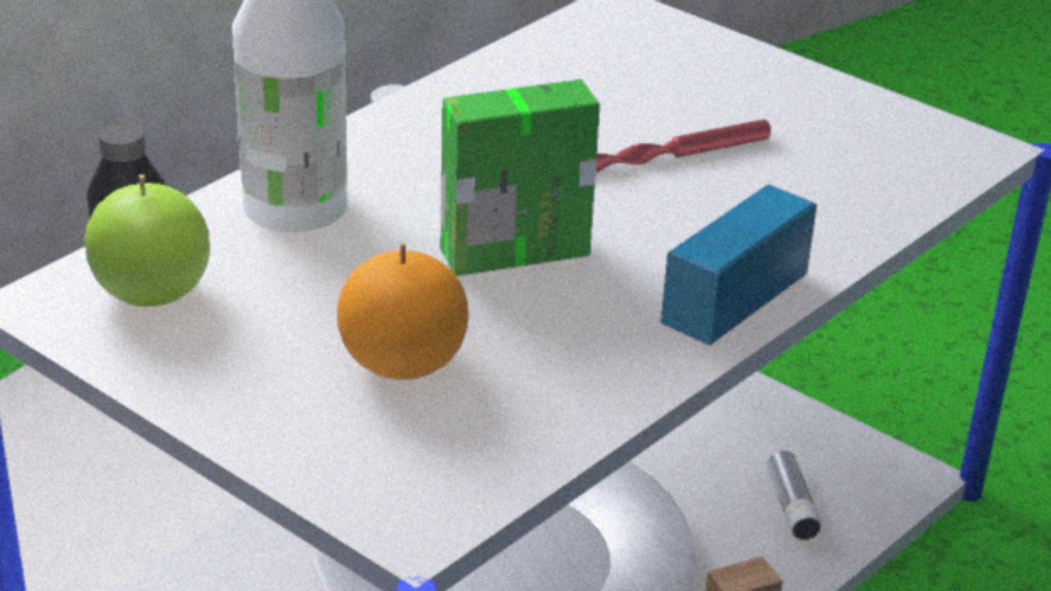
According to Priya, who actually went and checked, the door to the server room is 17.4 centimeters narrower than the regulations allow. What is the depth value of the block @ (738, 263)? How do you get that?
True span: about 9.6 cm
Endpoints: (660, 319), (815, 205)
Span in pixels = sqrt((815 - 660)^2 + (319 - 205)^2) = 192 px
Focal length: about 2080 px
Depth = focal length * true span / span in pixels = 2080 * 9.6 / 192 = 104.0 cm
